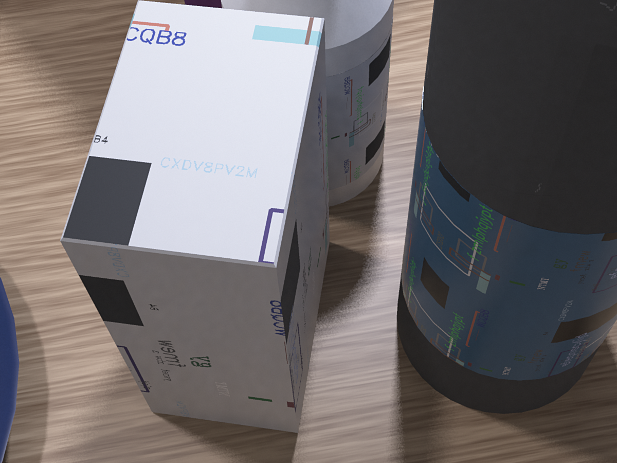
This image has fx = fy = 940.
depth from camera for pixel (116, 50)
about 50.4 cm

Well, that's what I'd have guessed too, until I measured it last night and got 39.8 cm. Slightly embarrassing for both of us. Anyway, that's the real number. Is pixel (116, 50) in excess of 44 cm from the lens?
no

